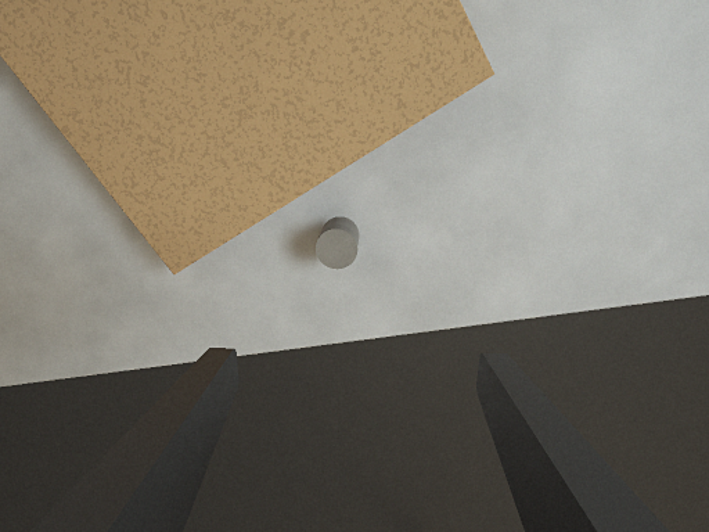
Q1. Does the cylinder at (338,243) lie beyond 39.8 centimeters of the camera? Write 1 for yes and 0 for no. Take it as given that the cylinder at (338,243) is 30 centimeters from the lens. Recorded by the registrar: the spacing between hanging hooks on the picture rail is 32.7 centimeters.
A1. 0

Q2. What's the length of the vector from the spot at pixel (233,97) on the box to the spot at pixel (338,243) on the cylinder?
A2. 11.2 centimeters

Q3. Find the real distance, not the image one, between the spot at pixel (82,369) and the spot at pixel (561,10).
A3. 46.4 centimeters

